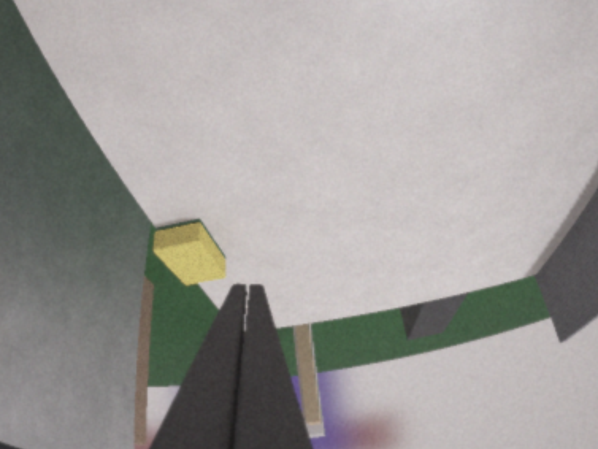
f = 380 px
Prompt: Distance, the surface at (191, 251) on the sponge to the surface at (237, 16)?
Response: 30.8 centimetres

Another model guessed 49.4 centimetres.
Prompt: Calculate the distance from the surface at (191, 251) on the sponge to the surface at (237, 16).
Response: 30.8 centimetres

